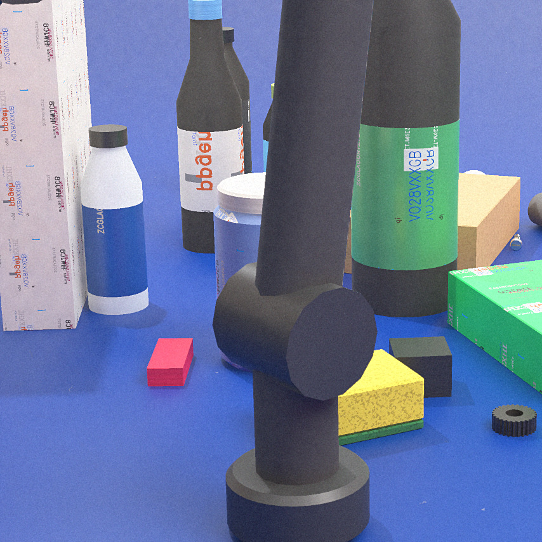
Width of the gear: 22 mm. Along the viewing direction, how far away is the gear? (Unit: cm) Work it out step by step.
Actual size ~ 2.2 cm, as given
Edge pixels: (492, 420), (536, 420)
Apparent size = 536 - 492 = 44 px
Focal length ~ 1370 px
Distance from the camera = focal length * actual size / apparent size = 1370 * 2.2 / 44 = 68.5 cm
